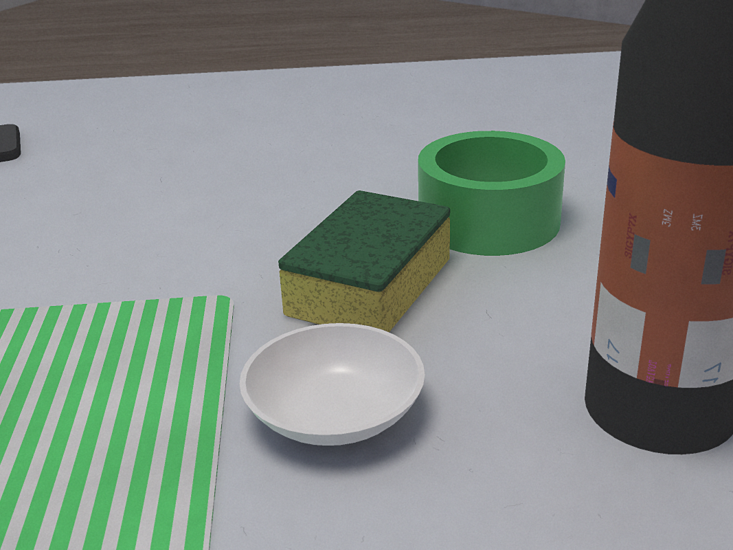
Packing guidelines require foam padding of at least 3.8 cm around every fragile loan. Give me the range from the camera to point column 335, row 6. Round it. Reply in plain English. Somewhere near 400 cm.
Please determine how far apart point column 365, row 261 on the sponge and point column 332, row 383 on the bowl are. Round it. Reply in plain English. Roughly 8 cm.
